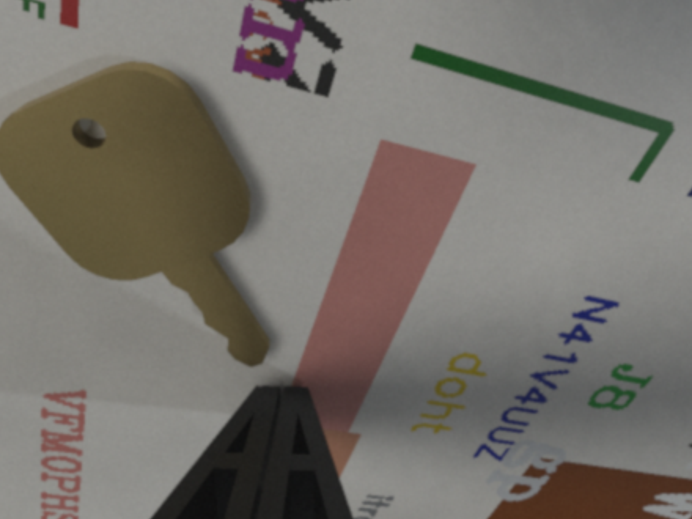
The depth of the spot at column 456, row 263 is 0.092 m.
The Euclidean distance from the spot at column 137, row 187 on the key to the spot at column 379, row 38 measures 0.037 m.
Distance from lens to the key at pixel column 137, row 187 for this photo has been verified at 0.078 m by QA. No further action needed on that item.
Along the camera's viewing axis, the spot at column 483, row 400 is 0.113 m out.
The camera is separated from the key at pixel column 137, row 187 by 0.078 m.
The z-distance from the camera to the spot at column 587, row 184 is 0.085 m.
